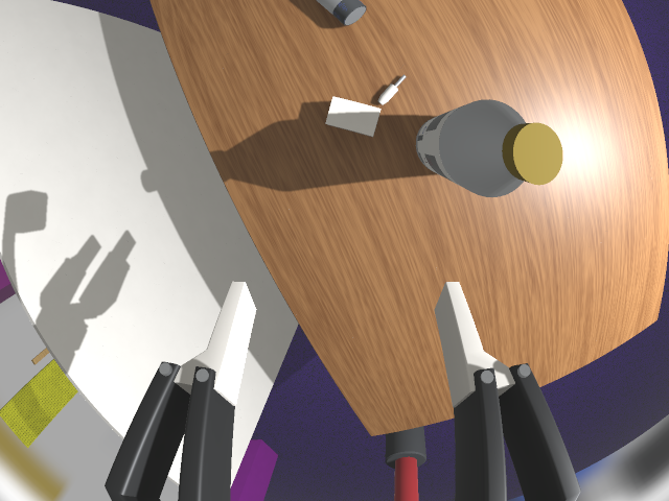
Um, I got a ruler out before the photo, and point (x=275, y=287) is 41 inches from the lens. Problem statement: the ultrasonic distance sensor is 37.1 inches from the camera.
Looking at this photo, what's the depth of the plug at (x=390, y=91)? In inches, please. 10.6
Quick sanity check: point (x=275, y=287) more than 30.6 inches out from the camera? Yes
